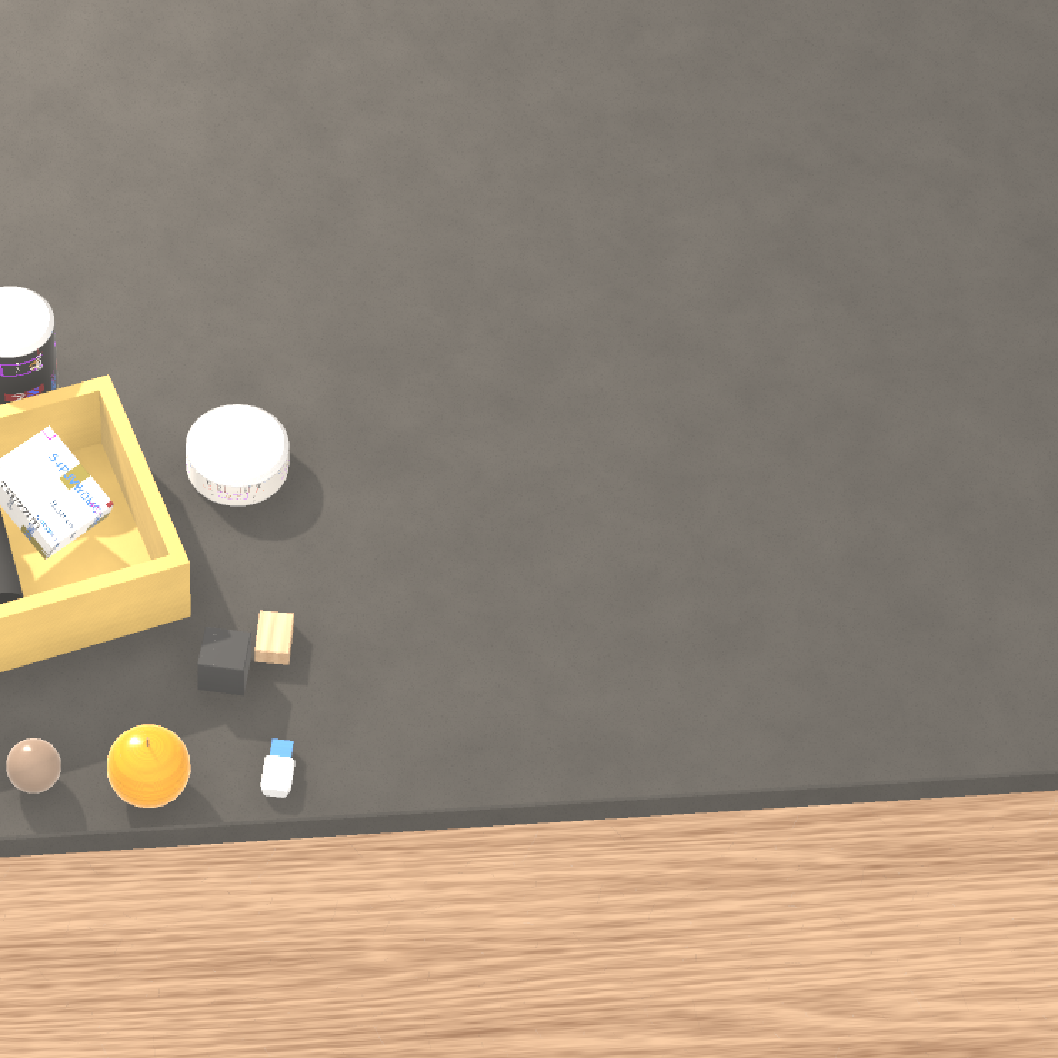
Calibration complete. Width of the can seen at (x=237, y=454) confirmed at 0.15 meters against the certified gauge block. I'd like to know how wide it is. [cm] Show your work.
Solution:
True span = 15.0 cm (as stated)
Answer: 15.0 cm
